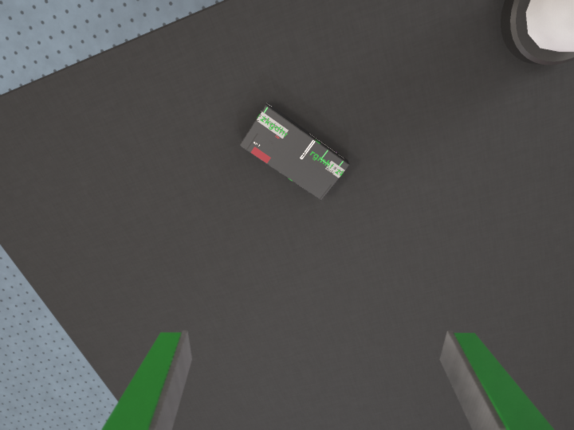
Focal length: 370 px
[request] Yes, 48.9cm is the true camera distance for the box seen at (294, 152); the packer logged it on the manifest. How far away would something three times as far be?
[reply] 146.7cm.
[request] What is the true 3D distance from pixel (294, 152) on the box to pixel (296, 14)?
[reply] 16.5cm.
